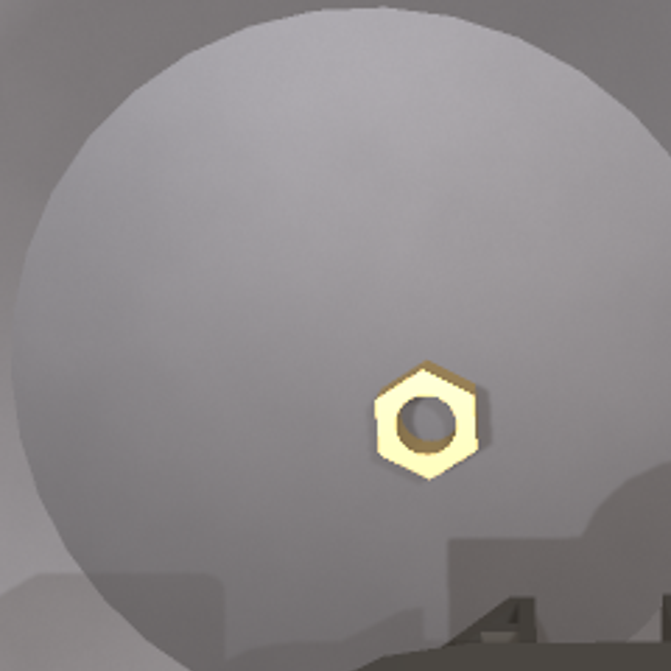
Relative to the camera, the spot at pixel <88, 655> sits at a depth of 0.26 m.
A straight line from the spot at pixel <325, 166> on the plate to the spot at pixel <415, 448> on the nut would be 0.06 m long.
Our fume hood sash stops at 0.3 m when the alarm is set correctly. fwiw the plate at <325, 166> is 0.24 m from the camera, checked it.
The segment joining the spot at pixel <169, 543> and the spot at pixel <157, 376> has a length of 0.04 m.
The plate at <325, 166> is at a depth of 0.24 m.
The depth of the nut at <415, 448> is 0.24 m.
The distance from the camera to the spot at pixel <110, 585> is 0.26 m.
